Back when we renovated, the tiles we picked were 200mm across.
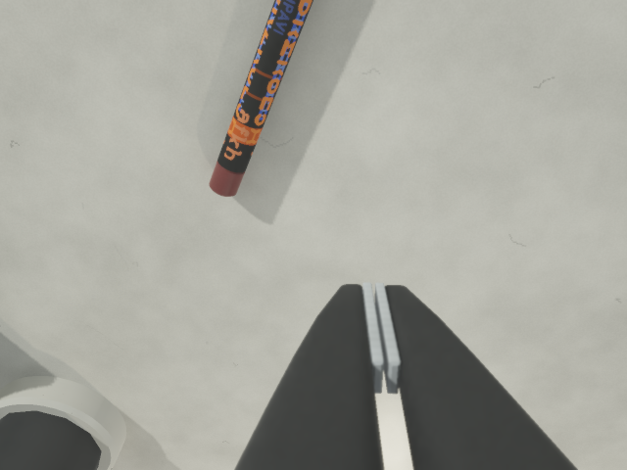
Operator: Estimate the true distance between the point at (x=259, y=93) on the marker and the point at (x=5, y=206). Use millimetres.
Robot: 151mm
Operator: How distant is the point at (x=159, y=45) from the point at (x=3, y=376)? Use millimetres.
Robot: 247mm
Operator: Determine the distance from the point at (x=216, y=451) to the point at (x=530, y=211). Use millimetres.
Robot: 267mm
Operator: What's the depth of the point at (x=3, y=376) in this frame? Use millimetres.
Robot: 318mm
